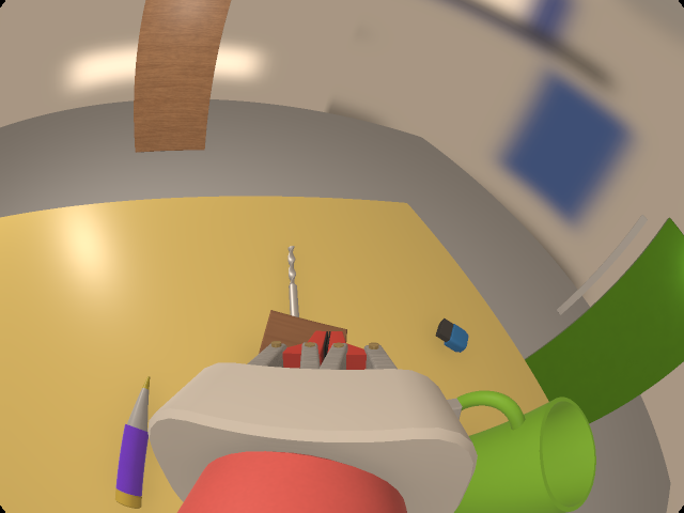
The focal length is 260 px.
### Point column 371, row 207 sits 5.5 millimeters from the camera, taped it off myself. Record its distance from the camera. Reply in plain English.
I think there's been a mix-up: it looks like 402 millimeters, not 5.5 millimeters.

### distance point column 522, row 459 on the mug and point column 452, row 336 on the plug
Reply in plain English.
About 163 millimeters, straight-line.

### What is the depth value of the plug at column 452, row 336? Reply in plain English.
Estimated at 244 millimeters.

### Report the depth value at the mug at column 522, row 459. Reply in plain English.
That's 84 millimeters.

